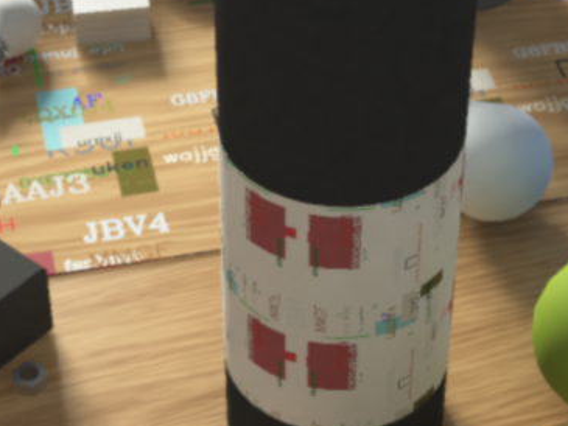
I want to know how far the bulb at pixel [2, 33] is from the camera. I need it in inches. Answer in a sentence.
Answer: It's roughly 37 in from the lens.
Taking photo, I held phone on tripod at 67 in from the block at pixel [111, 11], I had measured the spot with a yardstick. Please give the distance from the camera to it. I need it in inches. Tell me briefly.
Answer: 67 in, going by the figure you gave.
